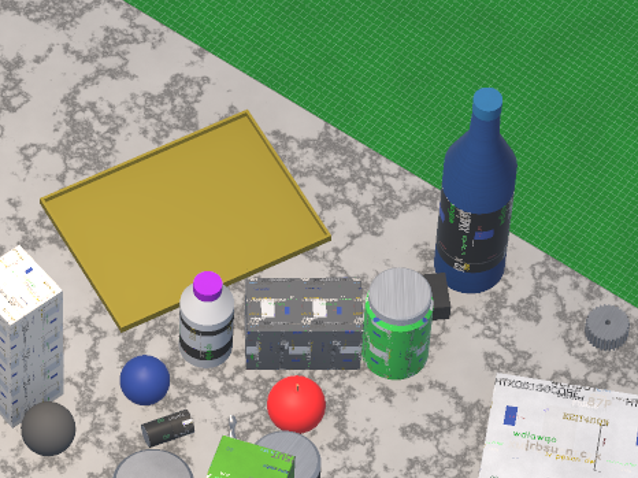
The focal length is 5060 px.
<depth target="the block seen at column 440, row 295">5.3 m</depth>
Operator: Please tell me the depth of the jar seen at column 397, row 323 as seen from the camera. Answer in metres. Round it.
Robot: 5.2
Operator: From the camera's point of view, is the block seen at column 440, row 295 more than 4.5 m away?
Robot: yes
